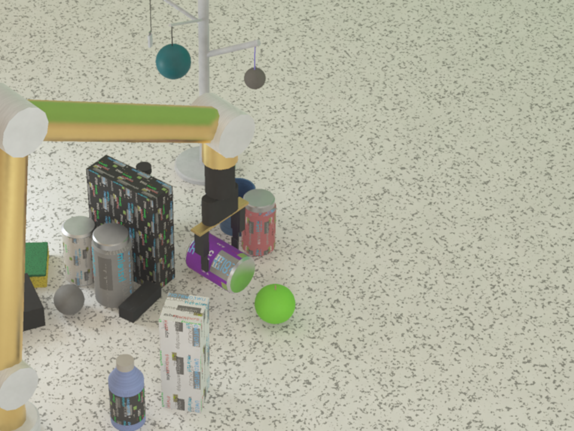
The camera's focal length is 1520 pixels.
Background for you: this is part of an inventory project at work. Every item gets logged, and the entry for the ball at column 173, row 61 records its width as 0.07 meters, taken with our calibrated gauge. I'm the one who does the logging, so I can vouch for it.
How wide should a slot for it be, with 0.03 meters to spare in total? Going by the figure you gave, it's 0.1 meters.
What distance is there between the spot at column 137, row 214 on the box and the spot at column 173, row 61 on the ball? The 3D distance between the spot at column 137, row 214 on the box and the spot at column 173, row 61 on the ball comes to 0.31 meters.
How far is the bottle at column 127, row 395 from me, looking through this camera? The distance from the camera to the bottle at column 127, row 395 is 2.69 meters.
